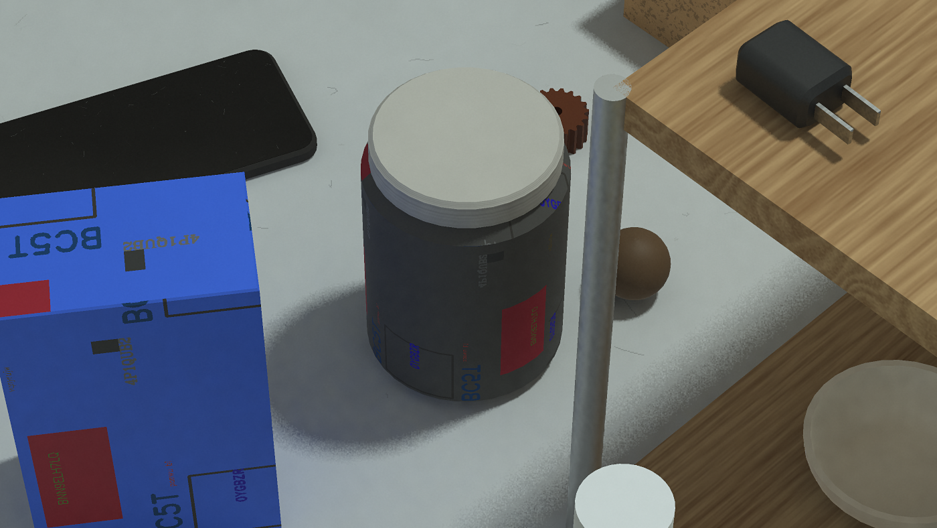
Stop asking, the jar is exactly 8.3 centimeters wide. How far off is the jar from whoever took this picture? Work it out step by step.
Actual size ≈ 8.3 cm (as stated)
Edge pixels: (363, 234), (567, 234)
Size in the image = 567 − 363 = 204 px
Focal length ≈ 2420 px
Distance from the camera = focal length × actual size ÷ size in the image = 2420 × 8.3 ÷ 204 = 98.5 cm
